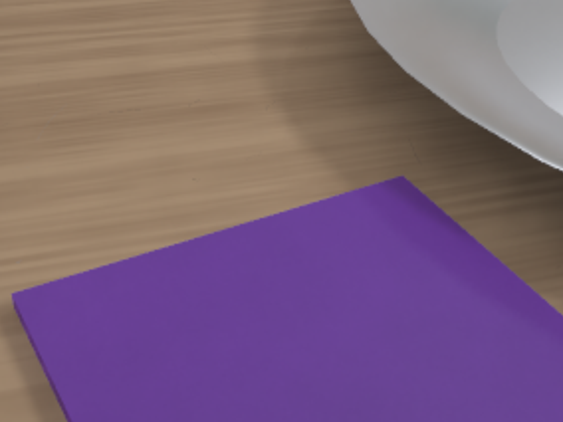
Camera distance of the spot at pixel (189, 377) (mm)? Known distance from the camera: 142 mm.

142

